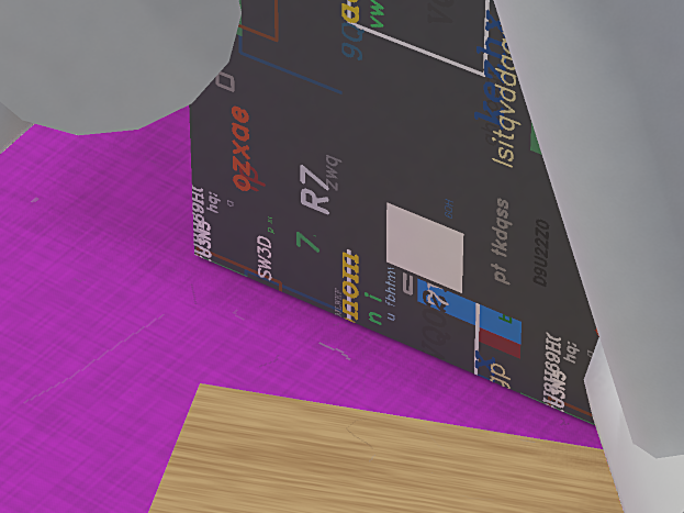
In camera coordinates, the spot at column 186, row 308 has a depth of 111.4 centimeters.
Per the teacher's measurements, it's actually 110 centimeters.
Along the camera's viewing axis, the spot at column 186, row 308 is 110 centimeters out.
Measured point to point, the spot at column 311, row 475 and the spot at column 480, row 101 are 12.1 centimeters apart.
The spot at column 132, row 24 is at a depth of 75.8 centimeters.
